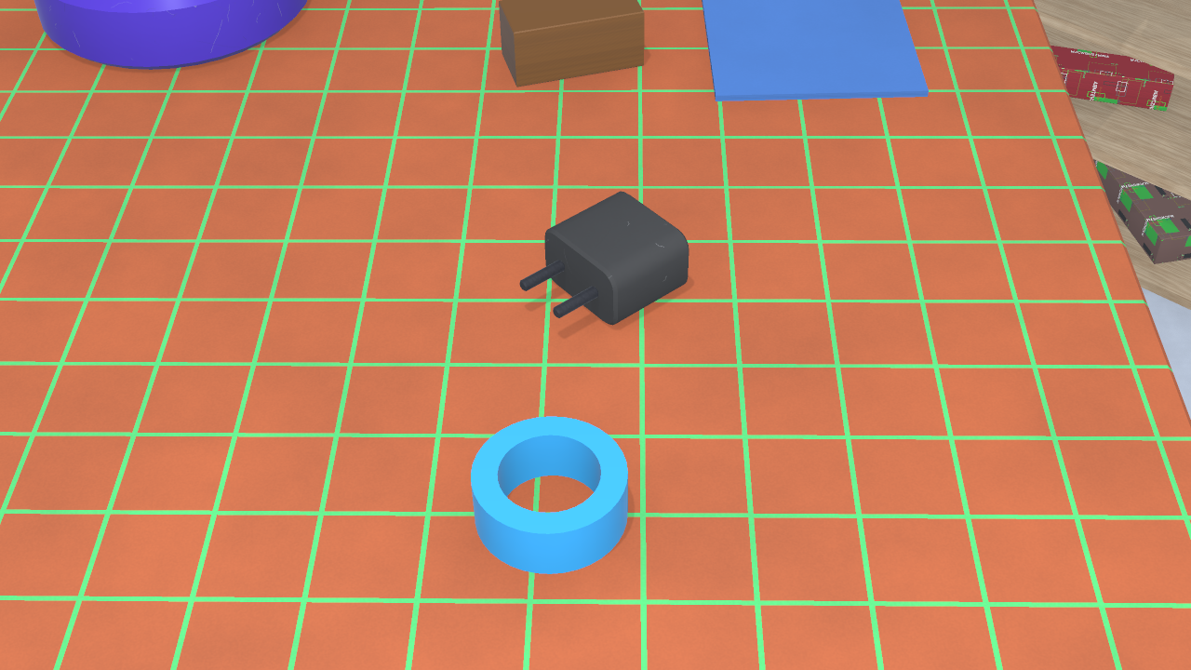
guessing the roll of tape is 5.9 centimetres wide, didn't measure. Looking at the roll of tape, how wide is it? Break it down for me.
Depth ≈ 46.1 cm
Opposite edges: (473, 495), (627, 495)
Size in pixels = 627 - 473 = 154 px
Focal length ≈ 1520 px
Real size = depth · size in pixels / focal length = 46.1 · 154 / 1520 = 4.7 cm
